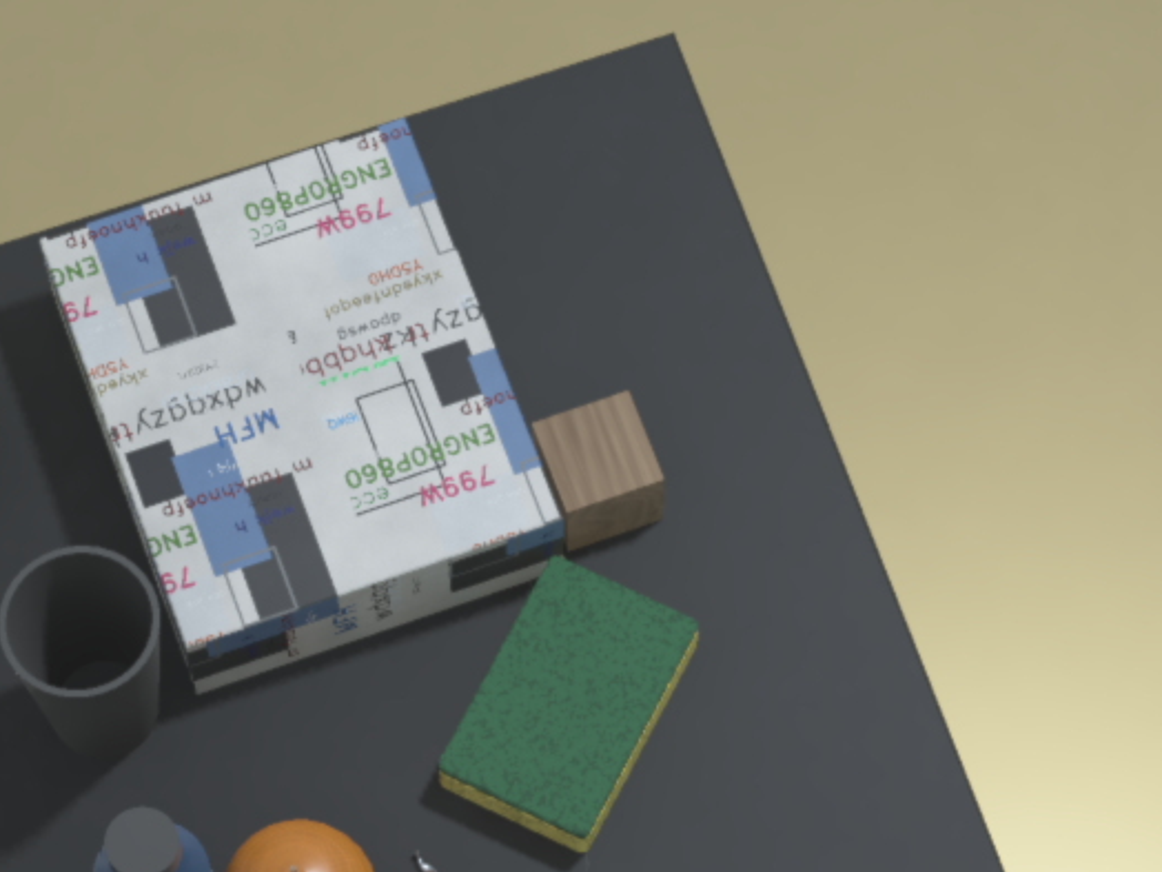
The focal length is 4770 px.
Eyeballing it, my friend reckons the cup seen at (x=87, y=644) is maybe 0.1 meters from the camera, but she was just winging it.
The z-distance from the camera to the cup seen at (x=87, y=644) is 2.07 meters.
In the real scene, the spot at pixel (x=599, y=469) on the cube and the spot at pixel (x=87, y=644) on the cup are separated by 0.23 meters, point to point.
